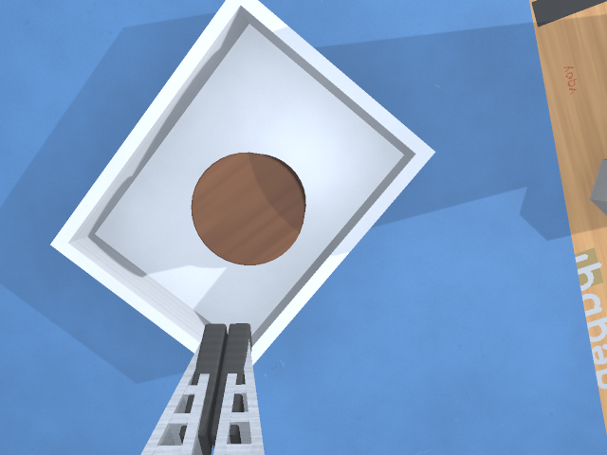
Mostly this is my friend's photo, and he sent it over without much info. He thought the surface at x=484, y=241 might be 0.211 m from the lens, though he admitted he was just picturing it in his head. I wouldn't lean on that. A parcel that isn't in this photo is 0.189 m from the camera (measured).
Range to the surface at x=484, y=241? 0.196 m.
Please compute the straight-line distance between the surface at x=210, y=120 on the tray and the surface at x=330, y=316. 0.11 m.
